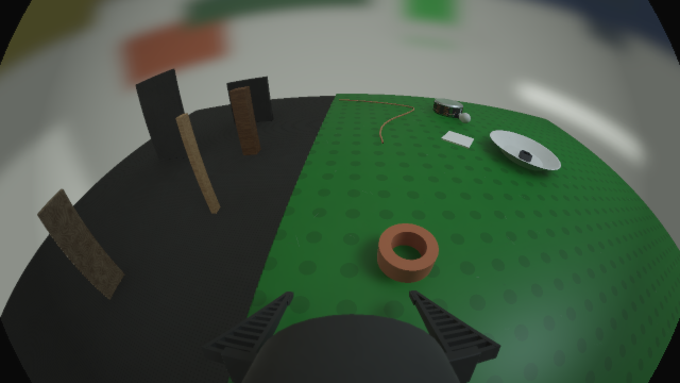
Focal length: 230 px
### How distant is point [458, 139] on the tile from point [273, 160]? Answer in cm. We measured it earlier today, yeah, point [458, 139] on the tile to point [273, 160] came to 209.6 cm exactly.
209.6 centimetres.

